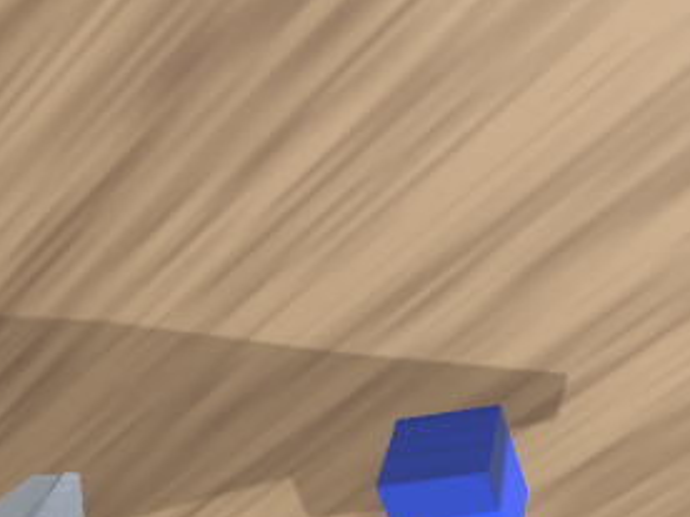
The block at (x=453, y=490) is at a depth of 17.1 cm.
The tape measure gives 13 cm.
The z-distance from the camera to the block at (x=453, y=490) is 13 cm.
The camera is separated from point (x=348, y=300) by 13.8 cm.
